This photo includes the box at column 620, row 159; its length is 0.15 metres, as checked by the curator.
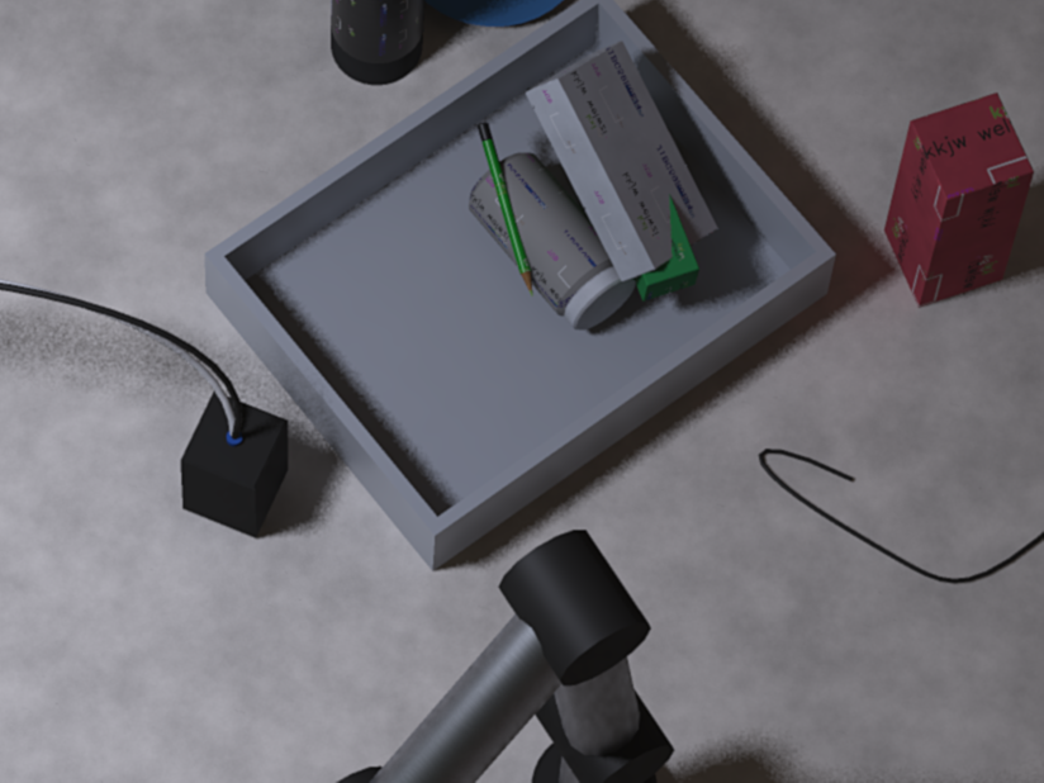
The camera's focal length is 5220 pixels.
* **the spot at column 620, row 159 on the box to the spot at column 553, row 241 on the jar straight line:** 0.08 metres
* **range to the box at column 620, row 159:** 3.62 metres
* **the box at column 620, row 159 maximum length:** 0.15 metres
